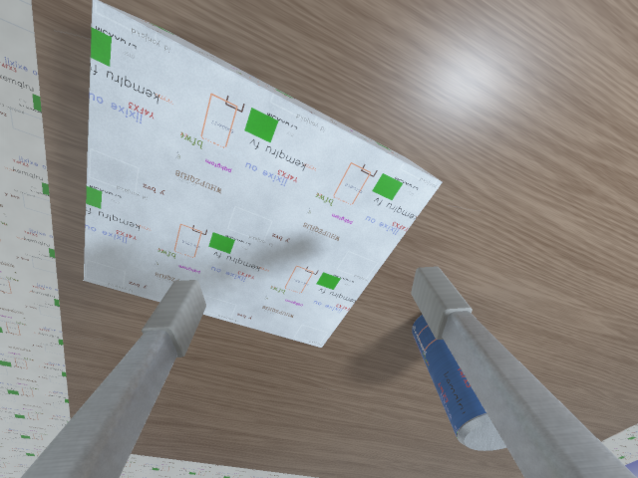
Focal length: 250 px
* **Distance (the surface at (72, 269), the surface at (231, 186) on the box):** 9 in
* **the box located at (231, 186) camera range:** 6 in
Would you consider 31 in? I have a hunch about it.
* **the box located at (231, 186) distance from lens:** 6 in
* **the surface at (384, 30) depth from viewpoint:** 7 in
